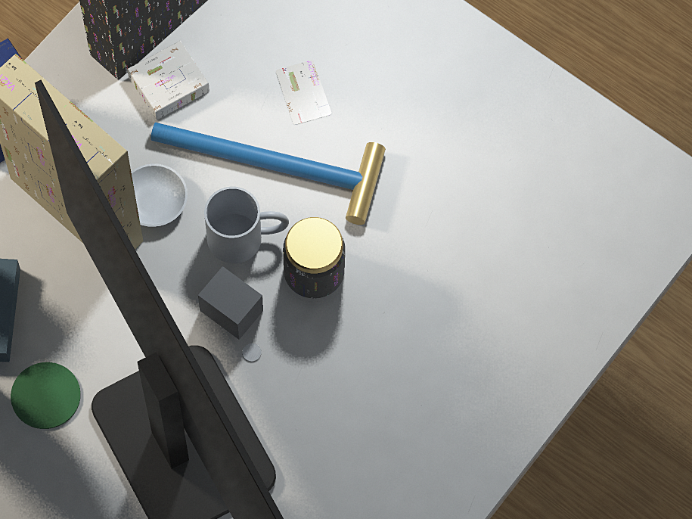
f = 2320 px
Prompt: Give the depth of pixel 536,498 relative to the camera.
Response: 3.8 metres.

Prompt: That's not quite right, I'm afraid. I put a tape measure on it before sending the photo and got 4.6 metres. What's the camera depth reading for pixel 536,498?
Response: 4.6 metres.

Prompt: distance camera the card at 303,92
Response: 3.8 metres.

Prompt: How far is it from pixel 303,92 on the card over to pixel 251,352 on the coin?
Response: 0.5 metres.

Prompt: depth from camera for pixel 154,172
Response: 3.7 metres.

